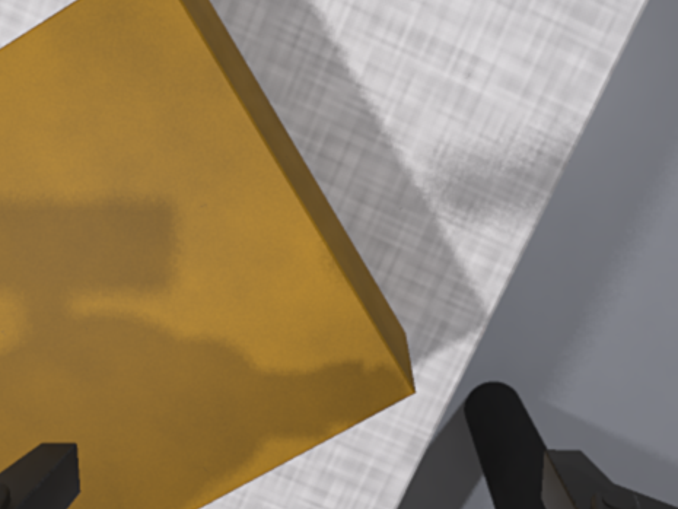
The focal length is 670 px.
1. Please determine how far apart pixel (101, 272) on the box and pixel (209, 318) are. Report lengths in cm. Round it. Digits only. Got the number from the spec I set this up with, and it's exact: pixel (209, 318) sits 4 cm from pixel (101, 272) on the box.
4
